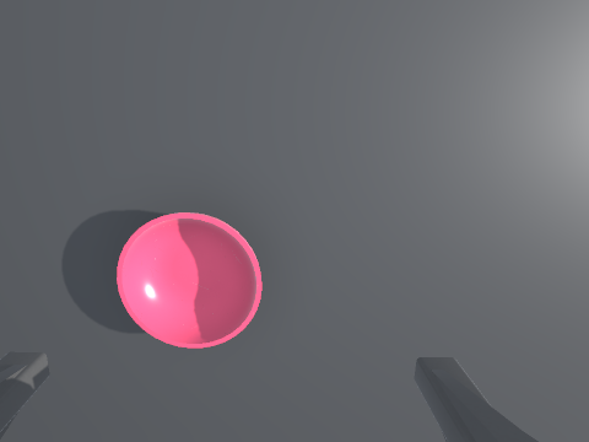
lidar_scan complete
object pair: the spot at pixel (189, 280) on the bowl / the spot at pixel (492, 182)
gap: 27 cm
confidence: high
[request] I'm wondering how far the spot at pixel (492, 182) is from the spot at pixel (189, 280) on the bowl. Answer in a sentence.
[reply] As the crow flies, the spot at pixel (189, 280) on the bowl to the spot at pixel (492, 182) is 27 cm.
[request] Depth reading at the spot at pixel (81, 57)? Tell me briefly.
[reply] The spot at pixel (81, 57) sits 28.3 cm from the camera.
